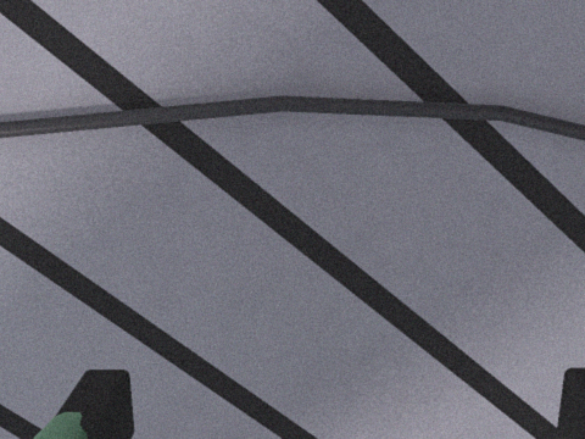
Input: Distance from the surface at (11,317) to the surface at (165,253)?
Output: 49 millimeters
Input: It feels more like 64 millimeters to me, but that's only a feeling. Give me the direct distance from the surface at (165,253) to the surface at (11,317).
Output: 49 millimeters
